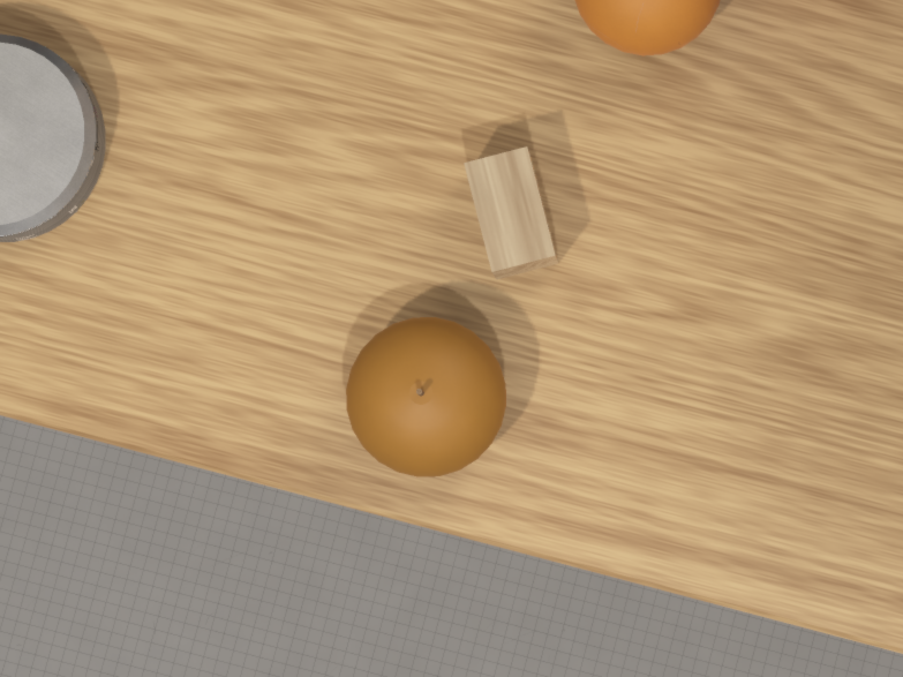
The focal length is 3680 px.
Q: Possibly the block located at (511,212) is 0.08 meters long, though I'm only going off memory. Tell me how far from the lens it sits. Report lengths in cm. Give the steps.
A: True span ≈ 5.0 cm
Edge pixels: (495, 154), (526, 271)
Span in pixels = √((526 − 495)² + (271 − 154)²) = 121 px
Distance from the camera = focal length × true span / span in pixels = 3680 × 5.0 / 121 = 152.1 cm
